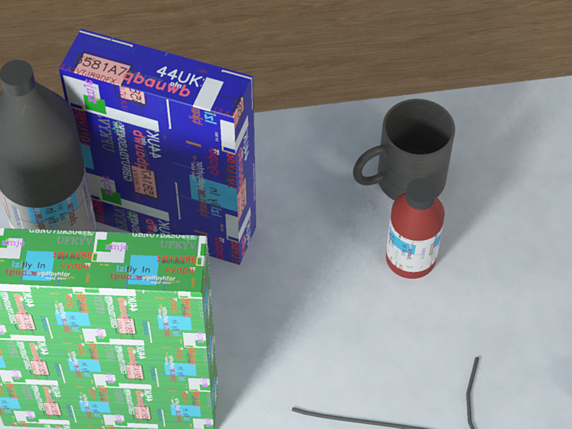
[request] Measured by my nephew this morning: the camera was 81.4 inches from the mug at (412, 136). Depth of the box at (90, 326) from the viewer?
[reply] 63 inches
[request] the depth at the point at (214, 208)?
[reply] 74.1 inches
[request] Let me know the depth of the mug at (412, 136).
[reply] 81.4 inches
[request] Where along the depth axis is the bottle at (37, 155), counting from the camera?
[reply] 67.1 inches
